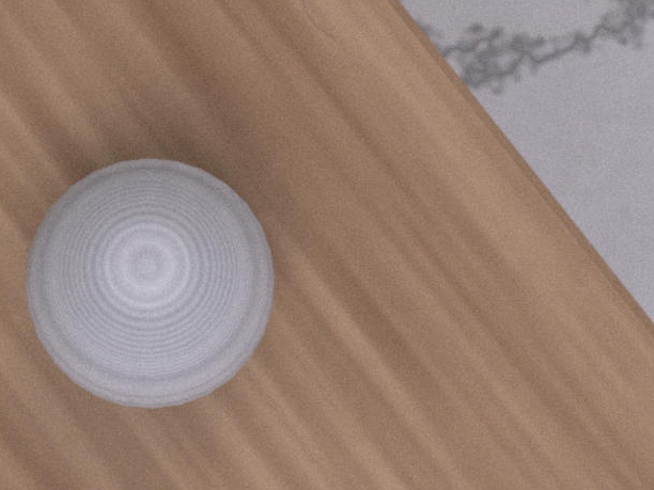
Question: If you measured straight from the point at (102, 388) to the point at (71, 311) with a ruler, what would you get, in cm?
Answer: Around 1.5 centimetres.

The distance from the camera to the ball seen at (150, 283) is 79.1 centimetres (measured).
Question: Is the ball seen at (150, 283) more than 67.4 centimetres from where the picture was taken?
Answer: Yes.

